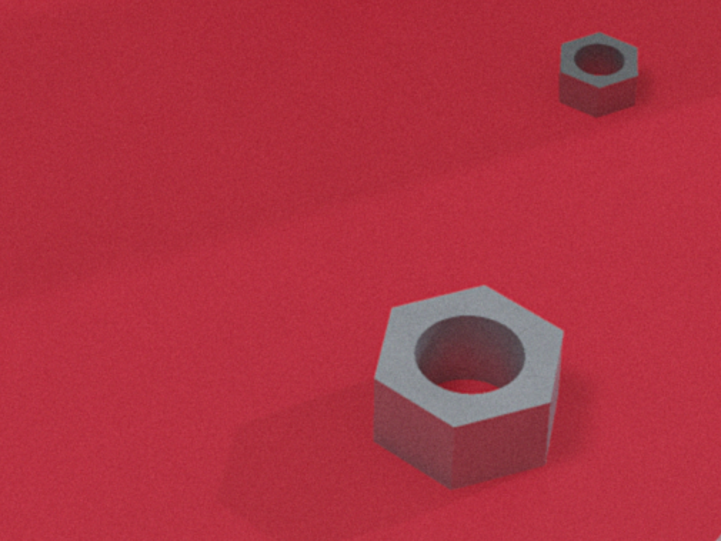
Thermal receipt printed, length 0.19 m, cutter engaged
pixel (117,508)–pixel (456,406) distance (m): 0.077
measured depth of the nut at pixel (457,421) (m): 0.595
